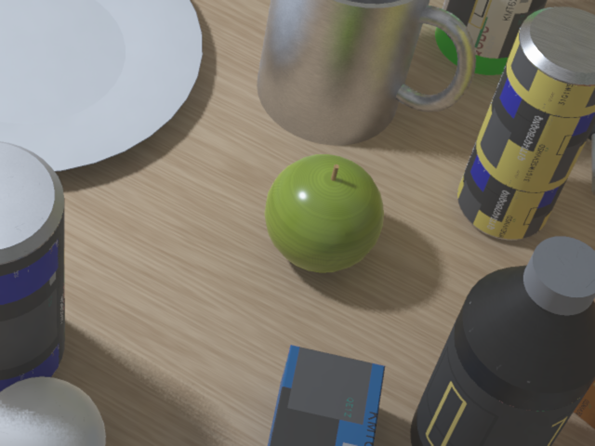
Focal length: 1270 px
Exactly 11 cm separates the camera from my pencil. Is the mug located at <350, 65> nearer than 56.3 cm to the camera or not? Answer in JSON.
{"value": false}
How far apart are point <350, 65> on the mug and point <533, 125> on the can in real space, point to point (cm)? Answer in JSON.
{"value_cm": 10.7}
